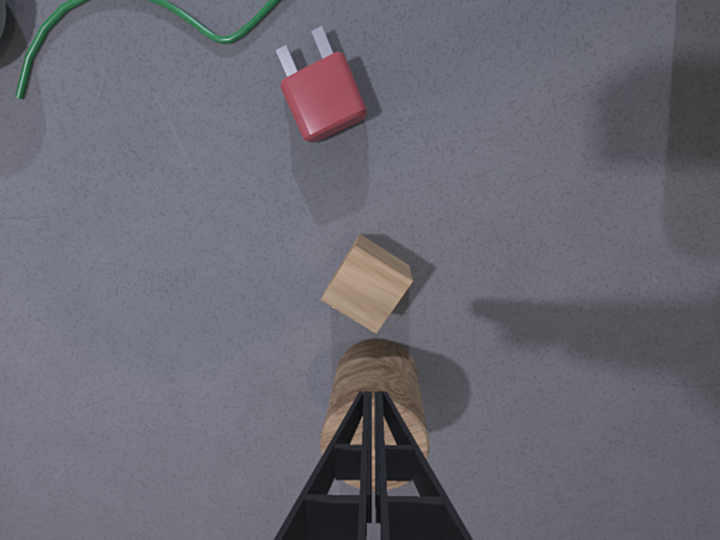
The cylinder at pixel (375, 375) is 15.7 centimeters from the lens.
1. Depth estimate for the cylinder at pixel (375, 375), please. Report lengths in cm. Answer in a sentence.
The z-distance from the camera to the cylinder at pixel (375, 375) is 15.7 cm.
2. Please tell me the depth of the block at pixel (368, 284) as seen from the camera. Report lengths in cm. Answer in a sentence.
The camera sees the block at pixel (368, 284) at a depth of 15.6 cm.
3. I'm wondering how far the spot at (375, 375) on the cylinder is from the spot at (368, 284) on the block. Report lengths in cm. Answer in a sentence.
As the crow flies, the spot at (368, 284) on the block to the spot at (375, 375) on the cylinder is 3.9 cm.
